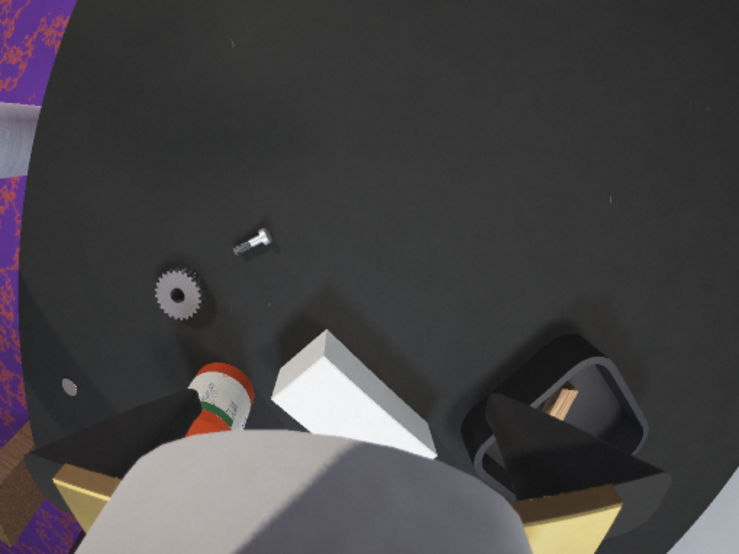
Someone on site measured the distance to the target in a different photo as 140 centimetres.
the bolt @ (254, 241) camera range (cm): 25.6
